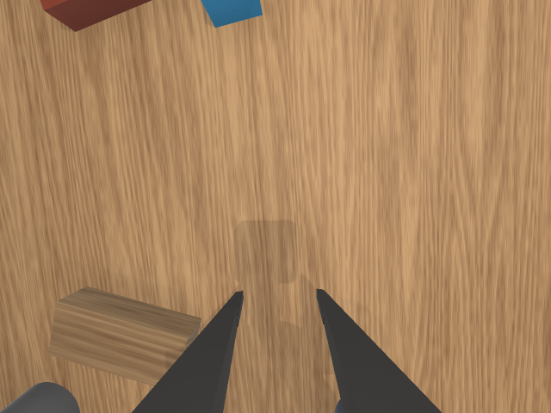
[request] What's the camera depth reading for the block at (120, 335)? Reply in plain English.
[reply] It's 22.5 centimetres away.
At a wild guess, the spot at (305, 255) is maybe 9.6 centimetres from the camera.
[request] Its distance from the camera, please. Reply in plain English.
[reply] Its depth is about 24 centimetres.
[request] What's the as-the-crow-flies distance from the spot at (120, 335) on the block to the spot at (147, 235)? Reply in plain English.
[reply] It comes to 8.7 centimetres.
